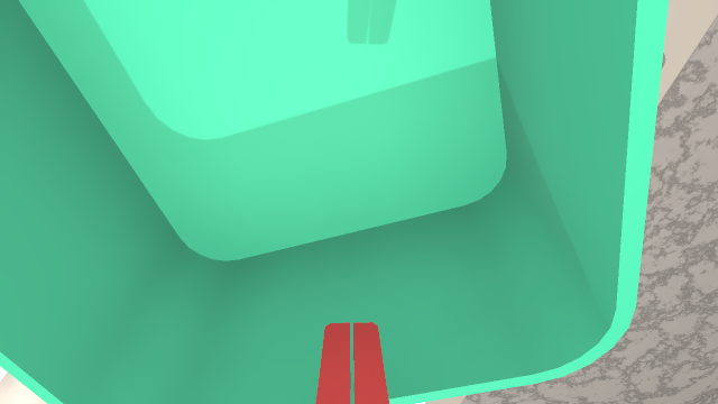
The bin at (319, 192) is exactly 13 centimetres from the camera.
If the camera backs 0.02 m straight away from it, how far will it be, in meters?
0.15 m

